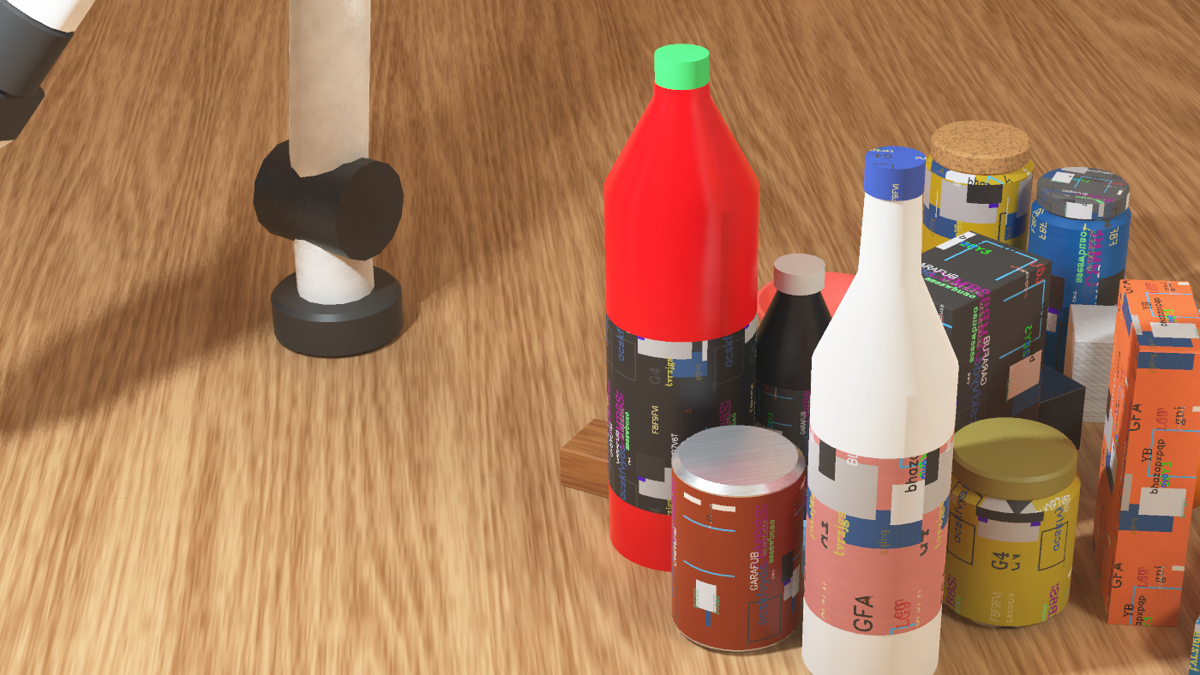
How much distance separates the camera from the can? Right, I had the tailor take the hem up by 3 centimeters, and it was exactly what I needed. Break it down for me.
Actual size ≈ 7.3 cm
Endpoints: (671, 538), (802, 538)
Size in pixels = 802 − 671 = 131 px
Focal length ≈ 2120 px
Depth = focal length × actual size / size in pixels = 2120 × 7.3 / 131 = 118.1 cm
